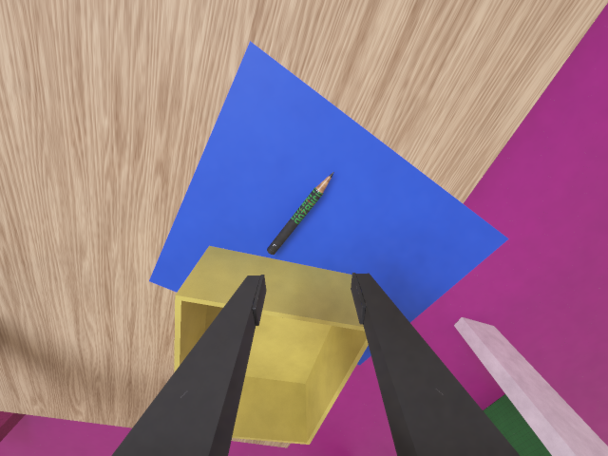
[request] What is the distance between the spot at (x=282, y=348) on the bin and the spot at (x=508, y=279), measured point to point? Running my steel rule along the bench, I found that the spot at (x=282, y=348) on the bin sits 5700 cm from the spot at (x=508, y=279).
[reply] I think there's been a mix-up: it looks like 133.9 cm, not 5700 cm.
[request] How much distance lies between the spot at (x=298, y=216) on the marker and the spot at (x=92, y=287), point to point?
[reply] I get 29.3 cm.
